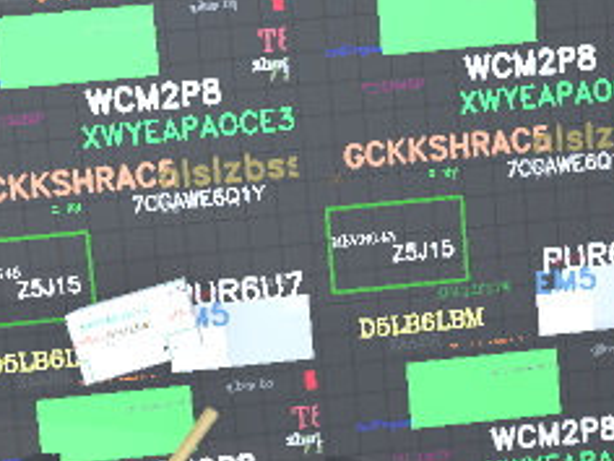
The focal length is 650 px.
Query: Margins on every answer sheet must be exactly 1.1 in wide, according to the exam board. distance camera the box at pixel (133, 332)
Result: About 12.7 in.
